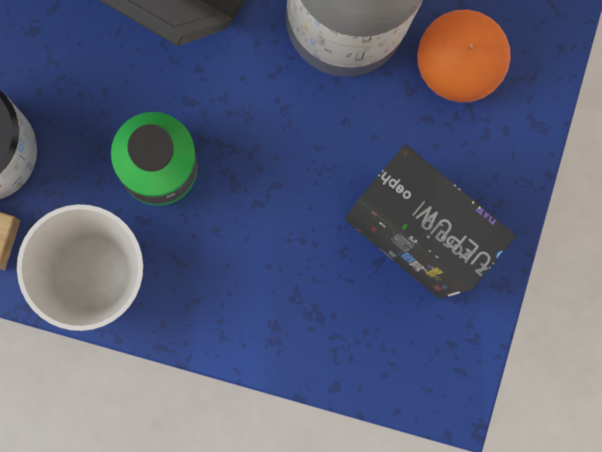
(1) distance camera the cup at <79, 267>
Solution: 49 inches
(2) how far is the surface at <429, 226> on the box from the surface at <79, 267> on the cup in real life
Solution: 11.5 inches
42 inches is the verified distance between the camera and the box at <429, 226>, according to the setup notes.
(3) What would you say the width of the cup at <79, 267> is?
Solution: 3.3 inches
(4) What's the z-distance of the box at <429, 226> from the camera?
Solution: 42 inches
